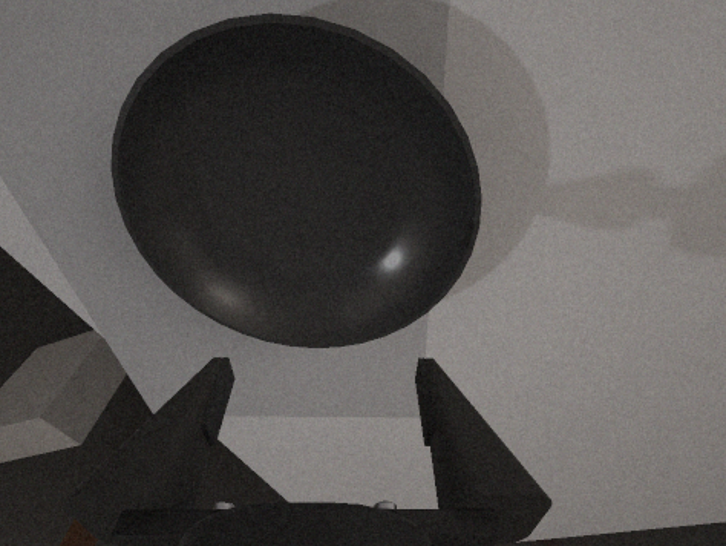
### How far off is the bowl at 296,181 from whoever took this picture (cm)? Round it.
23 cm

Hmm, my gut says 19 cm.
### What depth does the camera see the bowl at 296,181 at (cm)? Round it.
23 cm

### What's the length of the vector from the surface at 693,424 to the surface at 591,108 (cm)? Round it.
34 cm

